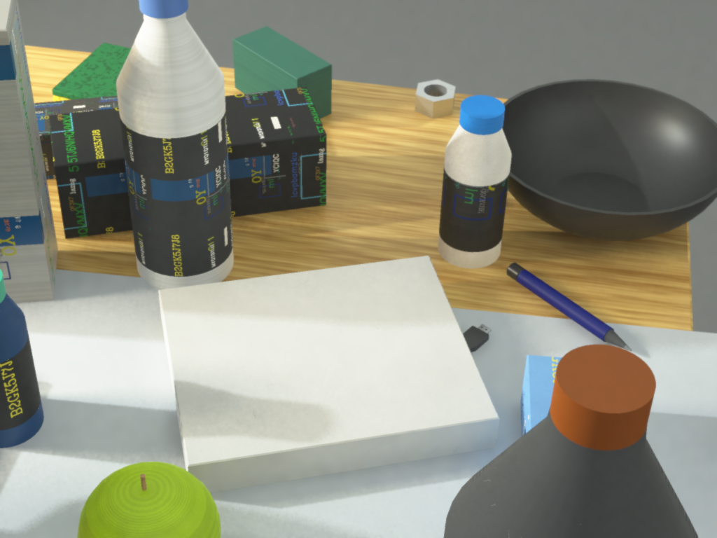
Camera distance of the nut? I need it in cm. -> 107 cm
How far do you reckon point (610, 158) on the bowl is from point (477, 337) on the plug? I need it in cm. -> 25 cm
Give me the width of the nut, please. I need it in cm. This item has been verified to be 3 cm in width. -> 3 cm
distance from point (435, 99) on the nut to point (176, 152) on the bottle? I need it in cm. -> 30 cm
